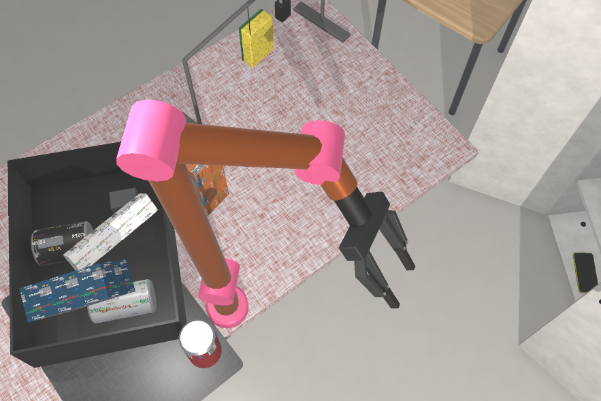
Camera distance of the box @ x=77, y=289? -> 117.4cm.
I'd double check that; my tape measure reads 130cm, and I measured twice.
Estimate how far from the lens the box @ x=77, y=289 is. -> 130cm.
